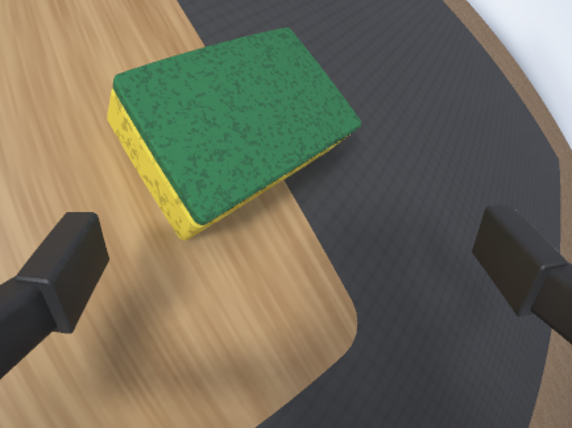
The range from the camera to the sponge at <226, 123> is 120 mm.
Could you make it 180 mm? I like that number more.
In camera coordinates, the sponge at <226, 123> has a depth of 120 mm.
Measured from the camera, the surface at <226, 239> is 138 mm away.
